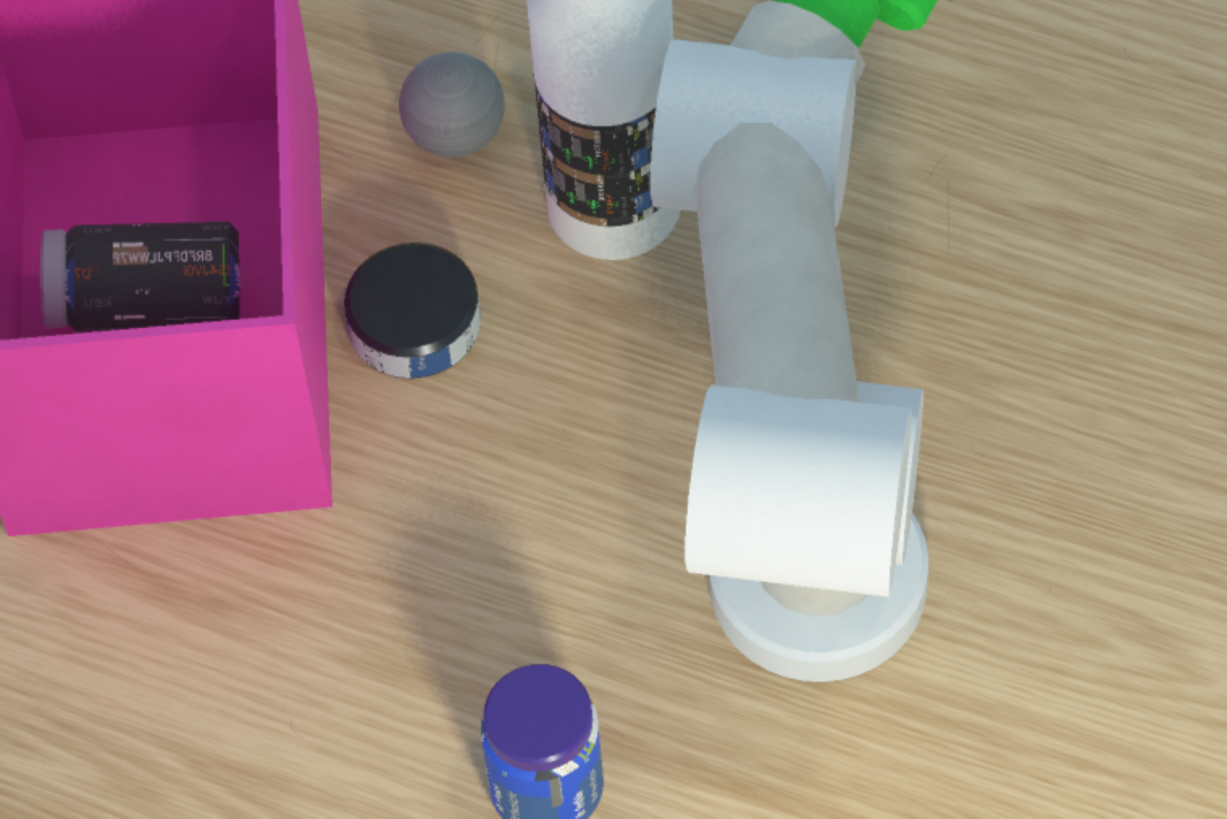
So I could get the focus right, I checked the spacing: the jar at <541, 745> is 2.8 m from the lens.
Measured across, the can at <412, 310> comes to 0.1 m.
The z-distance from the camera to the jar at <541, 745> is 2.8 m.
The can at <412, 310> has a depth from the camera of 3.1 m.
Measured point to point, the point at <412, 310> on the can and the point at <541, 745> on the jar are 0.4 m apart.
